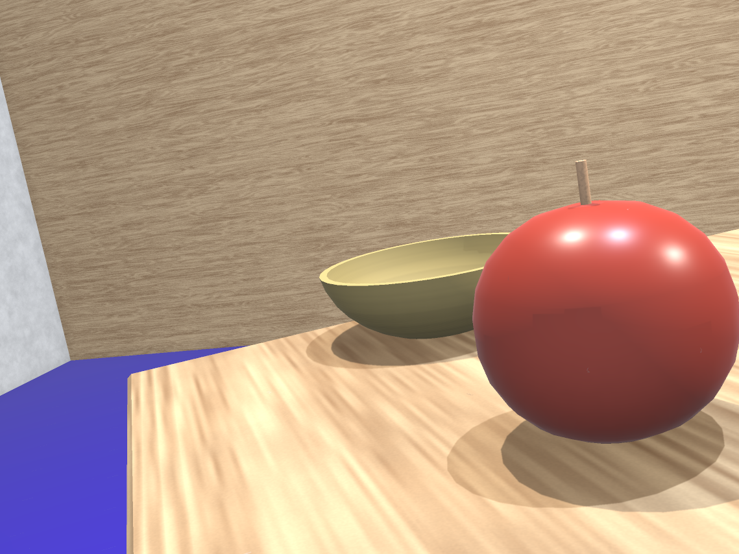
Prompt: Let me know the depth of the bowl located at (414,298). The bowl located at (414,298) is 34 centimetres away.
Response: 34 centimetres from the camera.

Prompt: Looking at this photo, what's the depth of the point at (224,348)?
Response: Depth: 479.7 centimetres.

